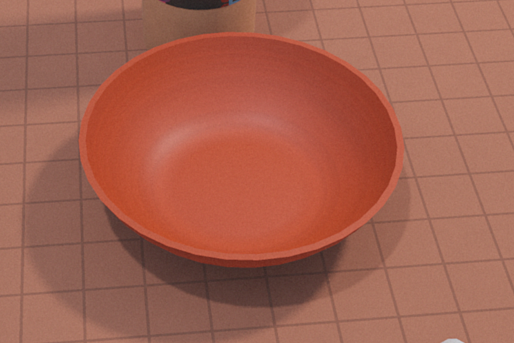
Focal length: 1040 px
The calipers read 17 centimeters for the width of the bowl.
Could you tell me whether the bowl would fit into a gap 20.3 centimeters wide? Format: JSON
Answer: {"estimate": true}
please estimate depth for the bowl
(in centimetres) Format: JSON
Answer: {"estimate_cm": 60.4}
